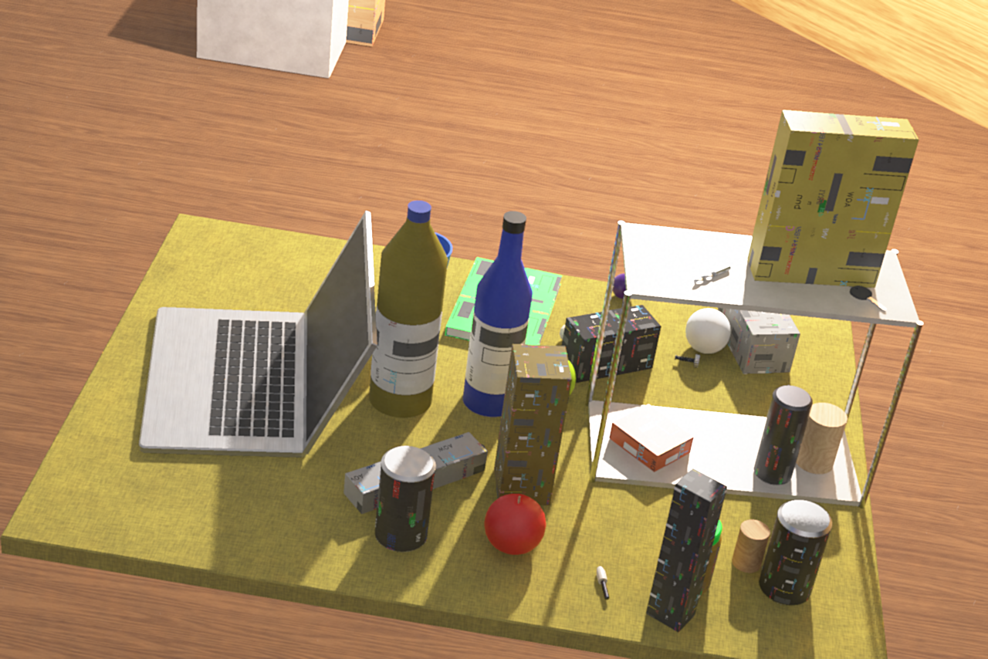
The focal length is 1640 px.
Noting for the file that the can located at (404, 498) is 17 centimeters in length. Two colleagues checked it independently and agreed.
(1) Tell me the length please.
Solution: 17 centimeters
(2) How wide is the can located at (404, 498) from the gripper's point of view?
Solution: 8 centimeters
